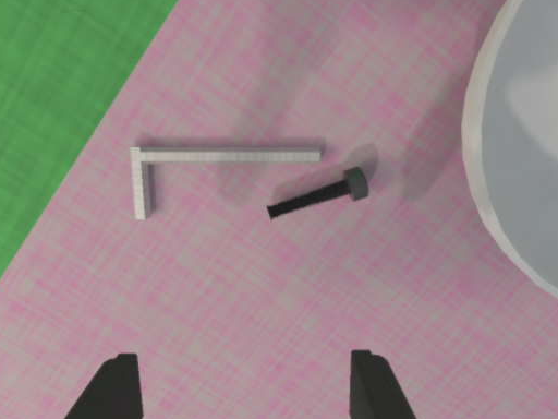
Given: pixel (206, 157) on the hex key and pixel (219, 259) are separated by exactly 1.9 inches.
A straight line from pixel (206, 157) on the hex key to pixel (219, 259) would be 1.9 inches long.
